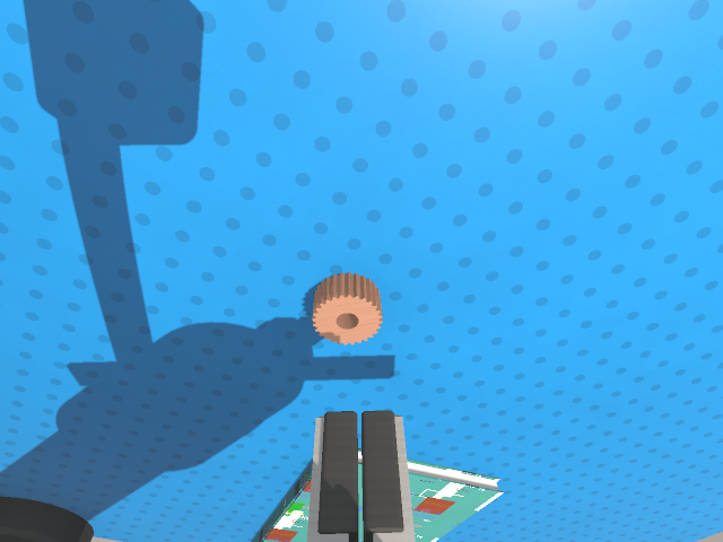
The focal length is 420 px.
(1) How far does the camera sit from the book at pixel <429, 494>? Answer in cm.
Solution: 26.3
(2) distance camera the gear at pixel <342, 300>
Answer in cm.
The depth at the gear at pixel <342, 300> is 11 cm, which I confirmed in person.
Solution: 11
